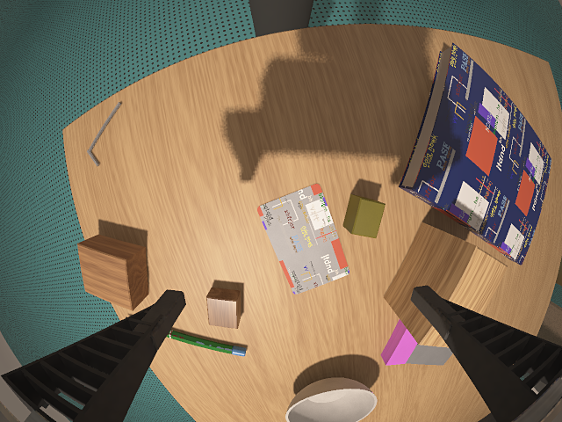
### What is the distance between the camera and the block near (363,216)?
~158 mm

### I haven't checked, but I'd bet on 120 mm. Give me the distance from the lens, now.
~158 mm

